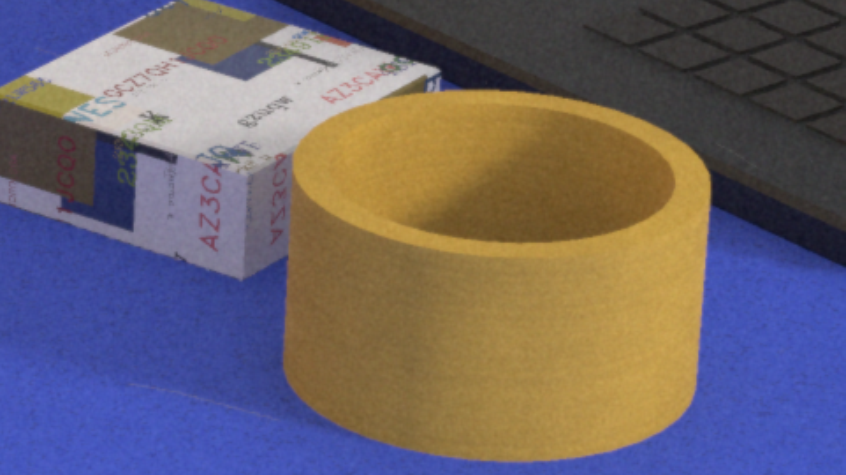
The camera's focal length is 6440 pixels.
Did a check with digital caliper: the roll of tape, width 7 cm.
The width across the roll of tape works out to 7 cm.
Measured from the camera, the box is 115 cm away.
